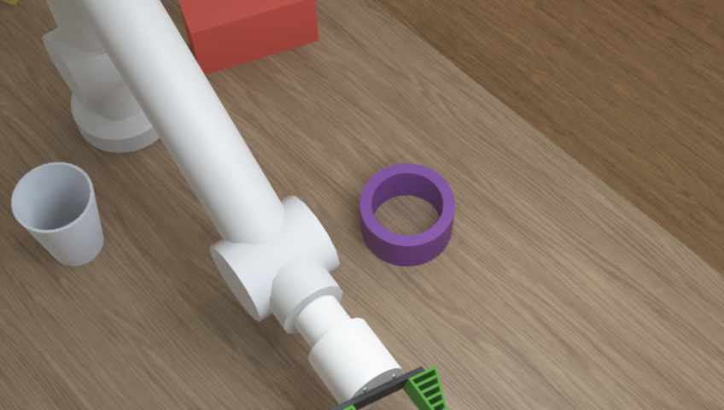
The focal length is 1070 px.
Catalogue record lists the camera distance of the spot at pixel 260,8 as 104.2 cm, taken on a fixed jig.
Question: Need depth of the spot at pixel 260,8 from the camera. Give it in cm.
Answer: It's 104.2 cm, as stated.

